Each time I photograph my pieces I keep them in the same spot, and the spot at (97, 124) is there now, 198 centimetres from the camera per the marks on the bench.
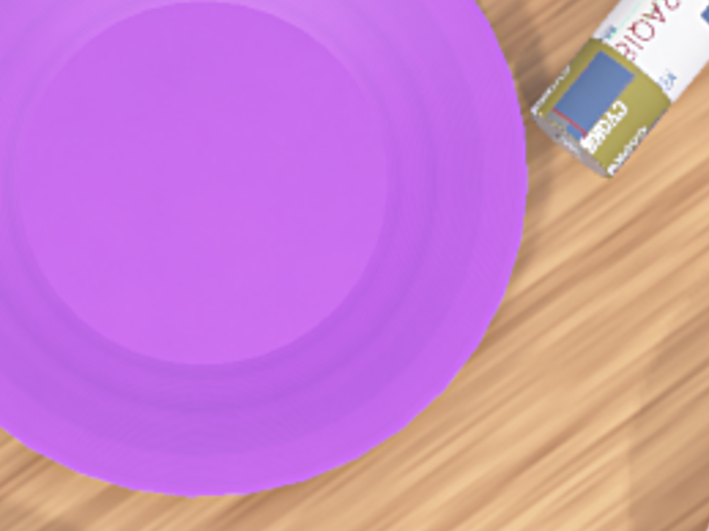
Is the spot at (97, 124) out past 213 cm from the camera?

no

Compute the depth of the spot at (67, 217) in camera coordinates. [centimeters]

The distance from the camera to the spot at (67, 217) is 198 cm.

